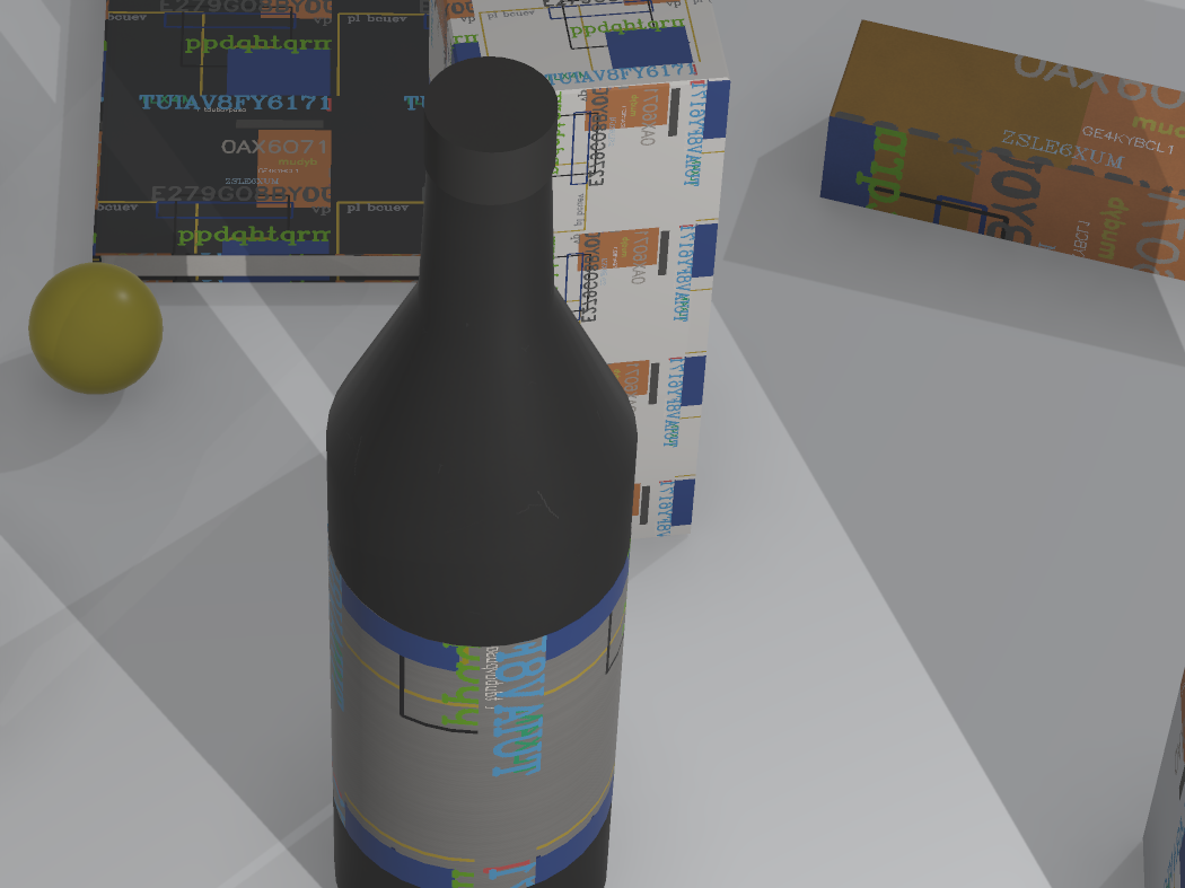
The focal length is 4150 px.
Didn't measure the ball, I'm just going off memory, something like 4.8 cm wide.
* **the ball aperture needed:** 3.9 cm
